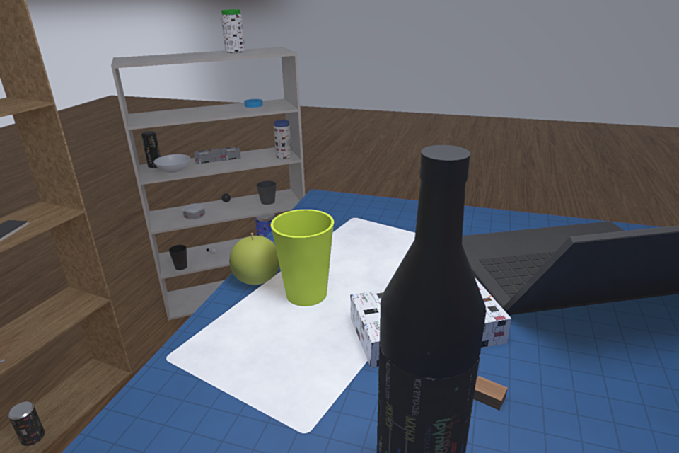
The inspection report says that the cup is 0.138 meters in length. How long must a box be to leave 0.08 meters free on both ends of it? 0.298 meters
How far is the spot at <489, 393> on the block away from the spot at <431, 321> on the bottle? 0.242 meters
